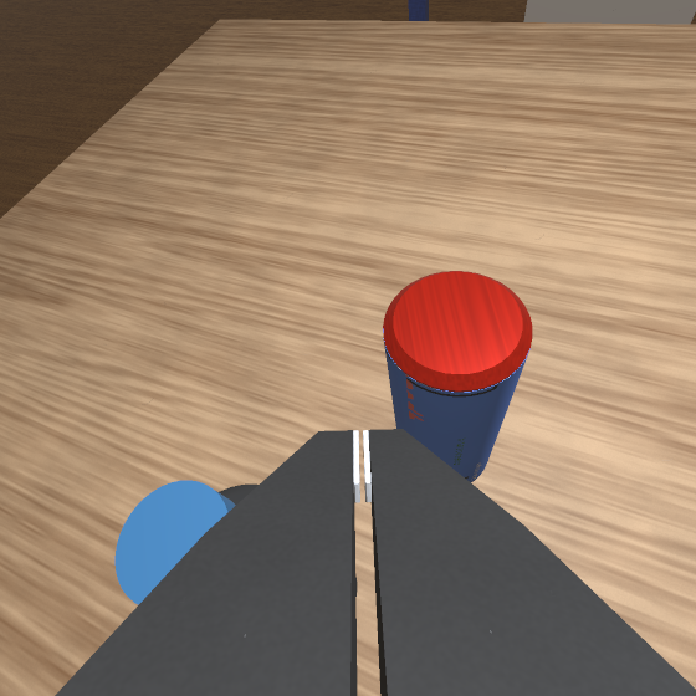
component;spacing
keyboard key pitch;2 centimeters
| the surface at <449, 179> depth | 40 centimeters |
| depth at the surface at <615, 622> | 4 centimeters |
